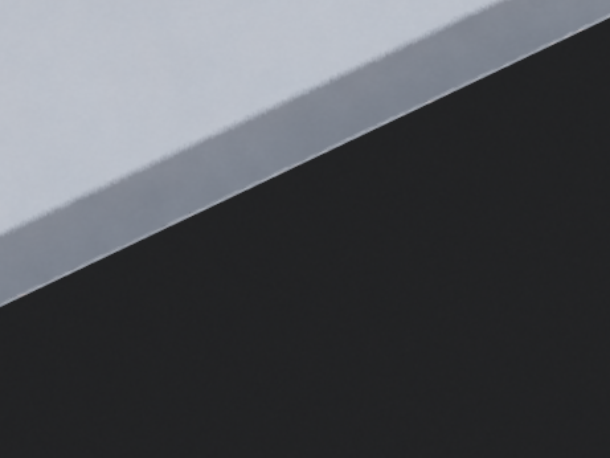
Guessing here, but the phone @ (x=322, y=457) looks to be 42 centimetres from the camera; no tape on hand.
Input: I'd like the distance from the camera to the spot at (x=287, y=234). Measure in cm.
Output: ~59.2 centimetres
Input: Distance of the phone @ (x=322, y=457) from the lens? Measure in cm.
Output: ~57.1 centimetres
